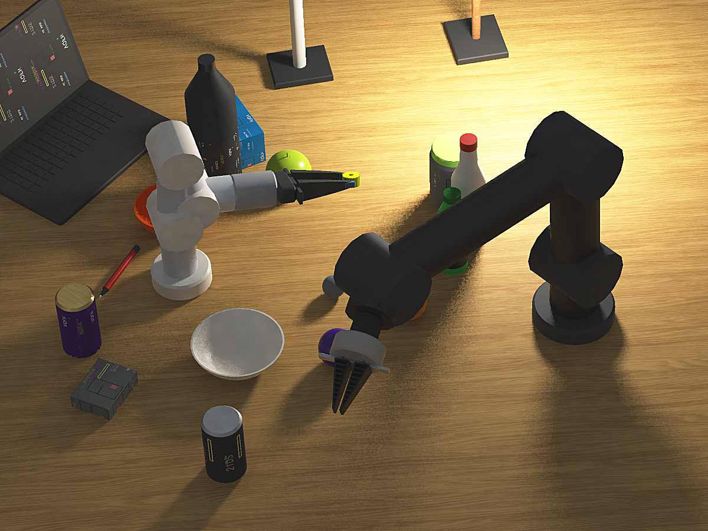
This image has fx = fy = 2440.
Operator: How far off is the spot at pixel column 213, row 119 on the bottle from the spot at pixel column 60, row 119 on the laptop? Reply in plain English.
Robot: roughly 0.44 m
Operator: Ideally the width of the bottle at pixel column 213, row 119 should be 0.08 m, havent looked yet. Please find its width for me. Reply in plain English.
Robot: Just about 0.09 m.
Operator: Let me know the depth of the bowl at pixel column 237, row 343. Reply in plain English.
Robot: Estimated at 4.13 m.
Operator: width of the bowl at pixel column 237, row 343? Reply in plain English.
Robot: About 0.16 m.
